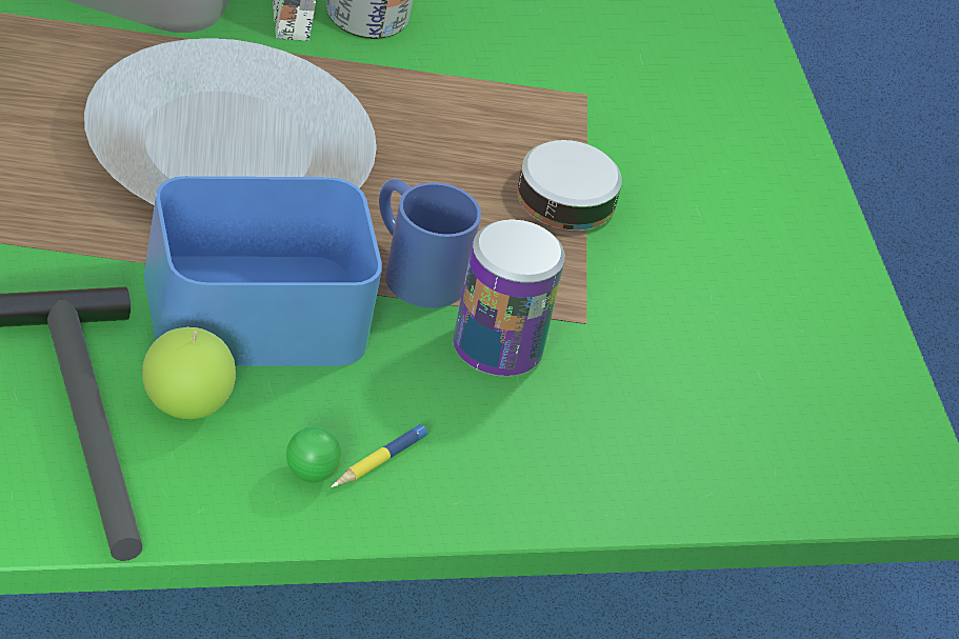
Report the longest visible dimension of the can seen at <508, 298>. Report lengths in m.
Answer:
~0.13 meters
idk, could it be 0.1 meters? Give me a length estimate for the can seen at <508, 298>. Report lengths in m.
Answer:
~0.13 meters
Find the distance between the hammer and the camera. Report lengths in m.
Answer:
~3.33 meters
